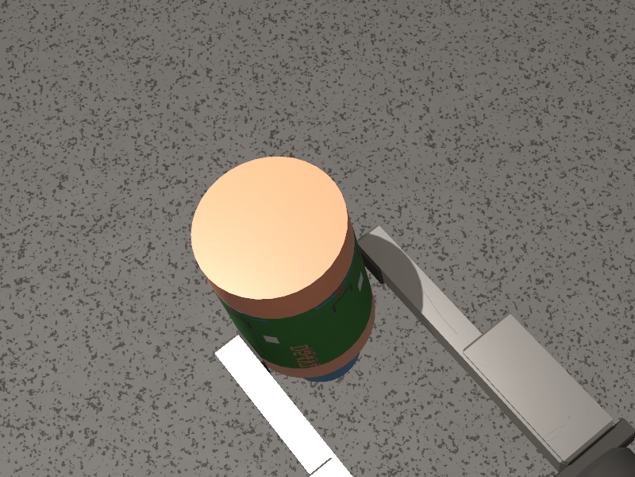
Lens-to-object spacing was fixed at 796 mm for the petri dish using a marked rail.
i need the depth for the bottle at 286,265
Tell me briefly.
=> Looks like 323 mm.
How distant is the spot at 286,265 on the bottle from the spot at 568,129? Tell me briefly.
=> Estimated: 1276 mm.
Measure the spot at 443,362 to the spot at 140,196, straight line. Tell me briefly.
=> About 460 mm apart.
